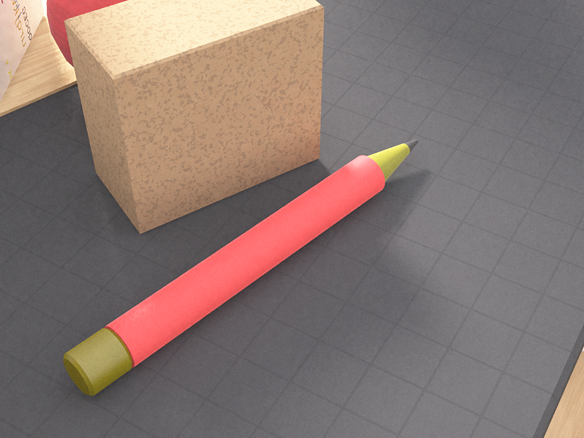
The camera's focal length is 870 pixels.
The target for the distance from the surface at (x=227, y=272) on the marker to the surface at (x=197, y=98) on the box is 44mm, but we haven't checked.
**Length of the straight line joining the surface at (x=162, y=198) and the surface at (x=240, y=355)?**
61mm.

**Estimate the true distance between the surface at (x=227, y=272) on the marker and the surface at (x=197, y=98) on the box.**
54mm.

